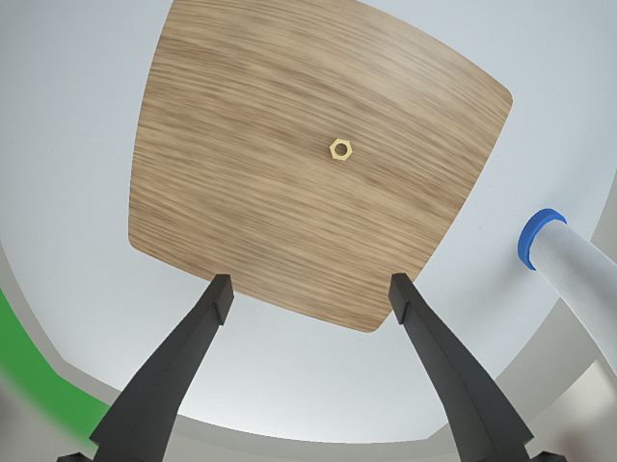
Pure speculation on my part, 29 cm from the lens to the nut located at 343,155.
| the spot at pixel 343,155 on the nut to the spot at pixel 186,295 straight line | 29.4 cm. |
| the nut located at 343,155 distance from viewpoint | 24.3 cm. |
